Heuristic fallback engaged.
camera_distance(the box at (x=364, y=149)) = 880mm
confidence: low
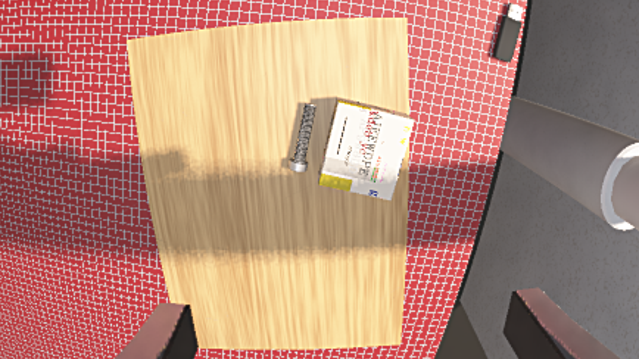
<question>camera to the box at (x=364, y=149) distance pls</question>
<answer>311mm</answer>
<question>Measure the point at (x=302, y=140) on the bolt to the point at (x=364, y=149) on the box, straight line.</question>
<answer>51mm</answer>
